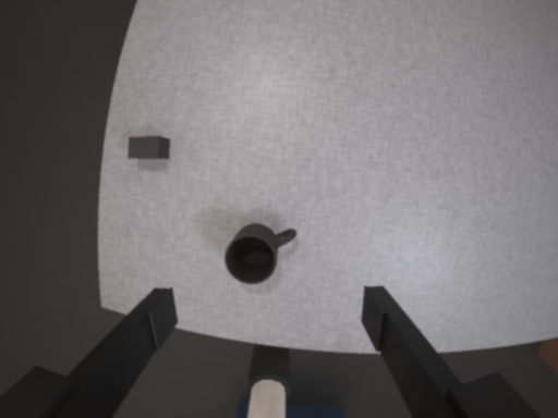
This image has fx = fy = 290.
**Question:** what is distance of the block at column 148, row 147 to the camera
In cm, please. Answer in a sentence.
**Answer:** In camera coordinates, the block at column 148, row 147 has a depth of 41.5 cm.

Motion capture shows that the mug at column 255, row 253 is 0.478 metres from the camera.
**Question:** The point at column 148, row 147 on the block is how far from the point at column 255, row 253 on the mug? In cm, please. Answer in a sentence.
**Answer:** Measured point to point, the point at column 255, row 253 on the mug and the point at column 148, row 147 on the block are 24.7 cm apart.

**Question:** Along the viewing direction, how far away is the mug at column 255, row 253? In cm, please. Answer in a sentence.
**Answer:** The camera is separated from the mug at column 255, row 253 by 47.8 cm.

